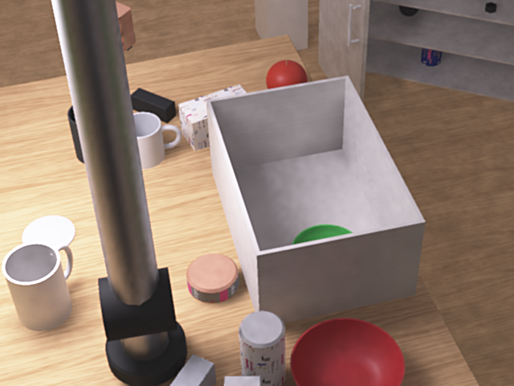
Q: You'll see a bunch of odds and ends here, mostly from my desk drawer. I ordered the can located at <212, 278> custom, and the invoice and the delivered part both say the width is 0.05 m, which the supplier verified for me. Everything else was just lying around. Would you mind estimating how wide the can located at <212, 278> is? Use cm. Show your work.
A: True size ≈ 5.0 cm (from the question)
No estimate is needed, so the answer is 5.0 cm.
